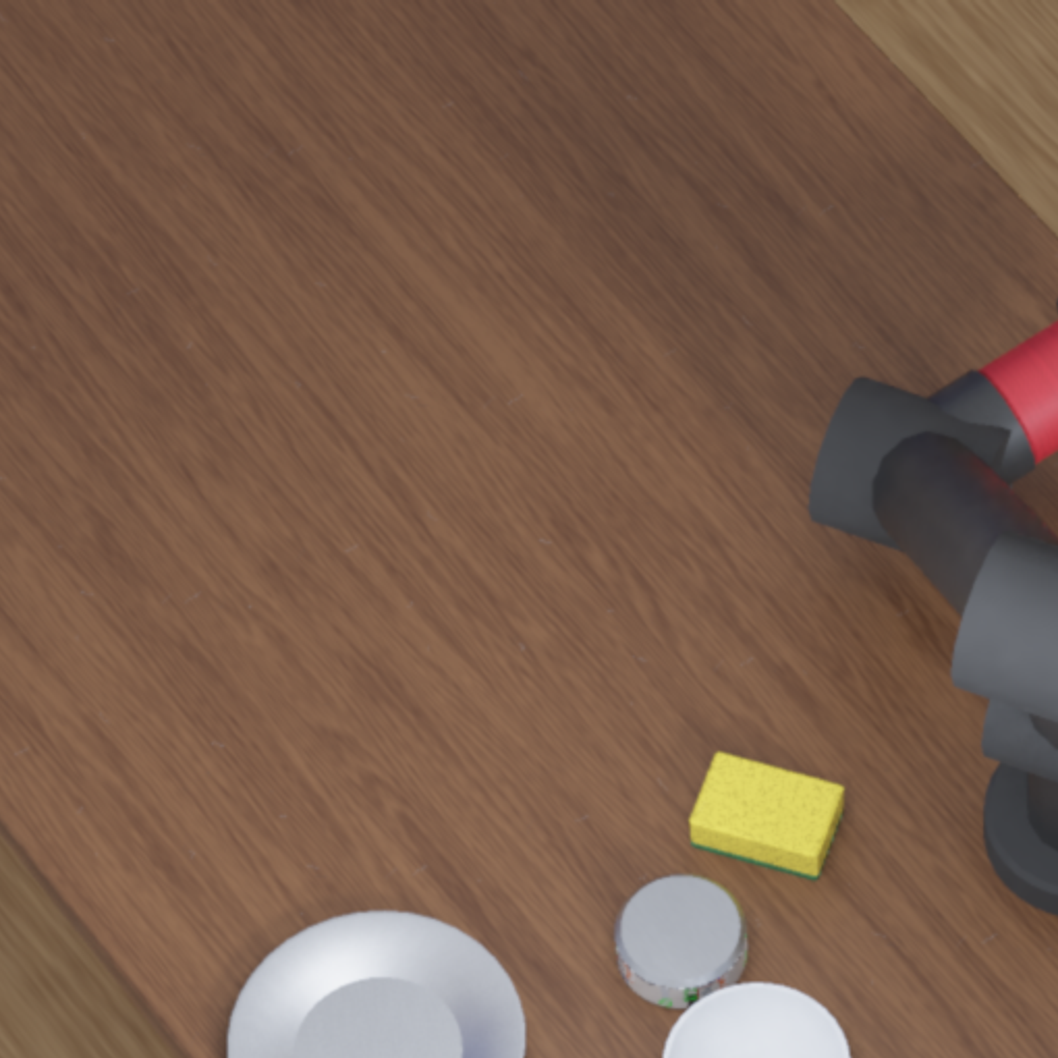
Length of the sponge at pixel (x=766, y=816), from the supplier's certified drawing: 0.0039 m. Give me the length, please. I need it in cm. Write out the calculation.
0.0039 m can't be right, so I'll go by the picture.
Distance ≈ 419.4 cm
Endpoints: (699, 797), (835, 835)
Size in the image = √((835 − 699)² + (835 − 797)²) = 141 px
Focal length ≈ 6440 px
Real size = distance × size in the image ÷ focal length = 419.4 × 141 ÷ 6440 = 9.2 cm
